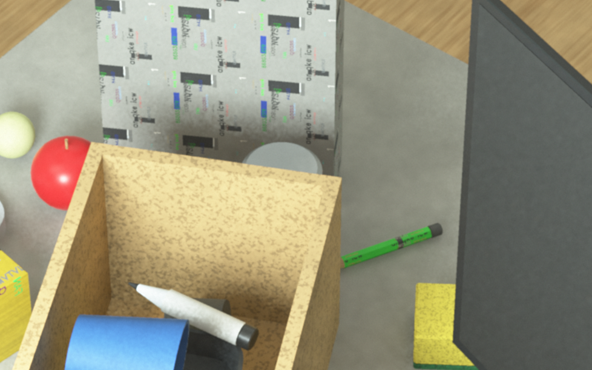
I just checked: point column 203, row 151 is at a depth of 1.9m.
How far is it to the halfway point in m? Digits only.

0.95

